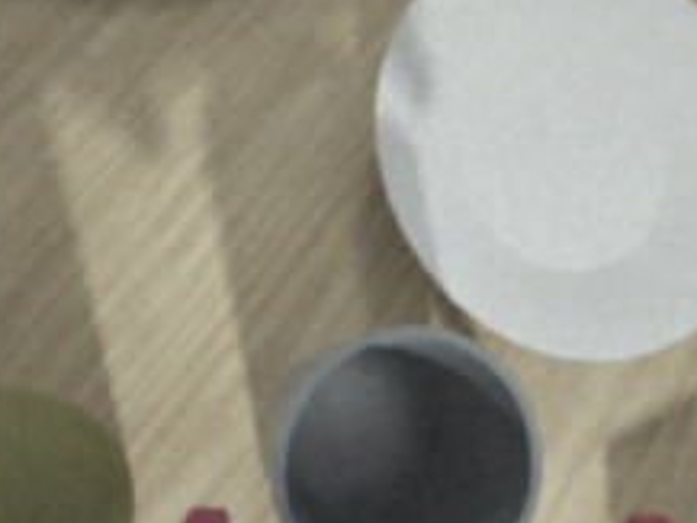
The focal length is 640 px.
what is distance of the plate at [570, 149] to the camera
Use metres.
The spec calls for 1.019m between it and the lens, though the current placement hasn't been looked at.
~0.254m.
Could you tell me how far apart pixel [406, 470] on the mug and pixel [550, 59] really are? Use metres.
~0.174m.
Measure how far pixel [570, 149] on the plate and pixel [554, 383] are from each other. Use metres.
~0.096m.
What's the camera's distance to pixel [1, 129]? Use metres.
~0.224m.
